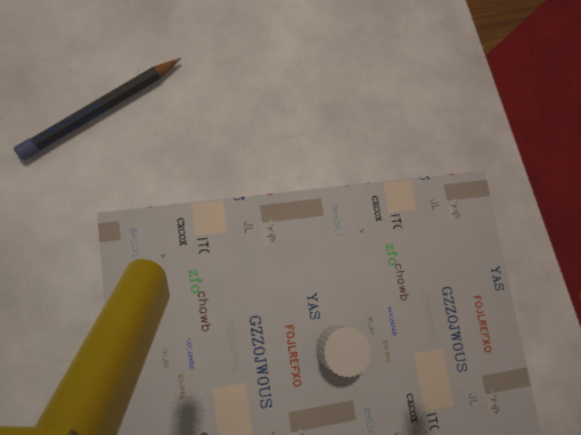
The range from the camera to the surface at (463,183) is 278 millimetres.
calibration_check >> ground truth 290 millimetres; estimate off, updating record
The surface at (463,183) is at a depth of 290 millimetres.
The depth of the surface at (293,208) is 269 millimetres.
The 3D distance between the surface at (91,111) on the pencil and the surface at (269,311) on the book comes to 162 millimetres.
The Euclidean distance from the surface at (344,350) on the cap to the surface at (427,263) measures 81 millimetres.
